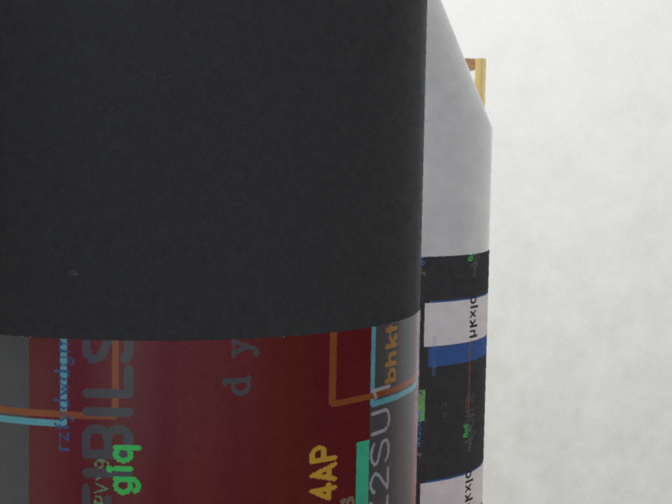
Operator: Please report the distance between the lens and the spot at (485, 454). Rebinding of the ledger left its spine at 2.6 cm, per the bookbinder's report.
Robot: 246.1 cm
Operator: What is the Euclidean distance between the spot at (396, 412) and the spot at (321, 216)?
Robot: 3.6 cm
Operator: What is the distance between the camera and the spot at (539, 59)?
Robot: 240.6 cm
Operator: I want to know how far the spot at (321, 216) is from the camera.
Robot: 19.5 cm
